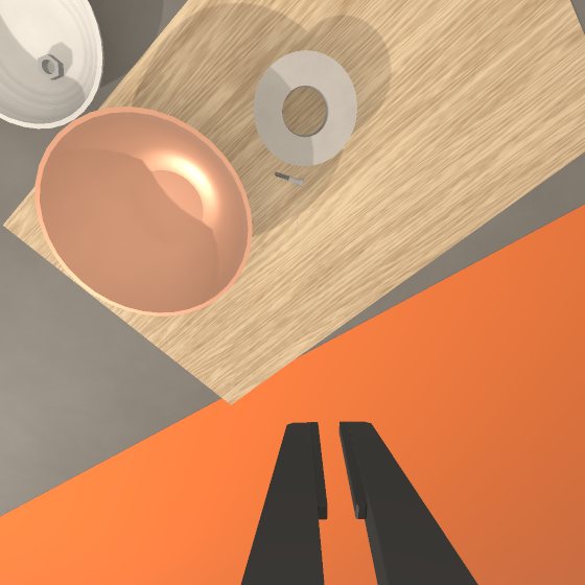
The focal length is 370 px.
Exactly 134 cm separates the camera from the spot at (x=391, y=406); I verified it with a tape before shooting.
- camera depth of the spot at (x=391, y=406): 134 cm
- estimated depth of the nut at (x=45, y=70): 25 cm
